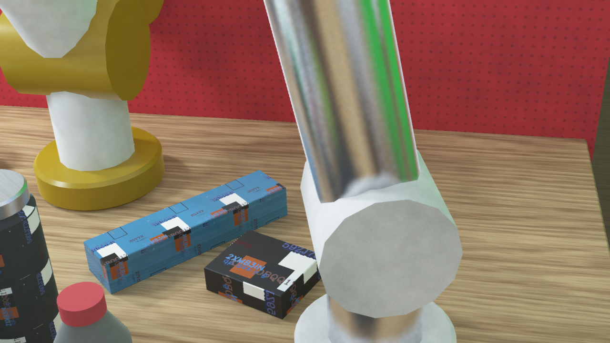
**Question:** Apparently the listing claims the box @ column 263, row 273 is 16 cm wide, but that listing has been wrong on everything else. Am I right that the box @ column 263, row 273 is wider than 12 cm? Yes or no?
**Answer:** No.

